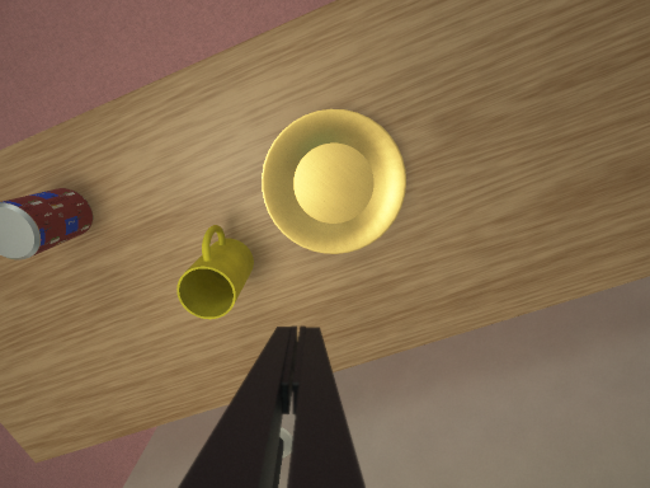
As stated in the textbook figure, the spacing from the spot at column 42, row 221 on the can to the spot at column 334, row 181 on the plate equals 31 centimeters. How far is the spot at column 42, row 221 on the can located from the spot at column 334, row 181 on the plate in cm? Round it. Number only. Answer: 31
